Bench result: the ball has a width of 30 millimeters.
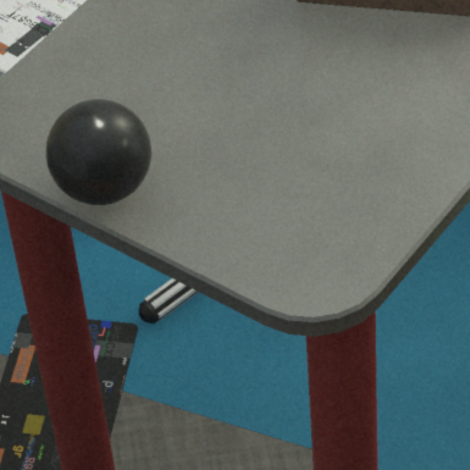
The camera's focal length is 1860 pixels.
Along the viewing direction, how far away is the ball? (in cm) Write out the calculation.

Actual span ≈ 3.0 cm (given)
Edge pixels: (45, 151), (150, 151)
Span in the image = 150 - 45 = 105 px
Depth = focal length * actual span / span in the image = 1860 * 3.0 / 105 = 53.1 cm
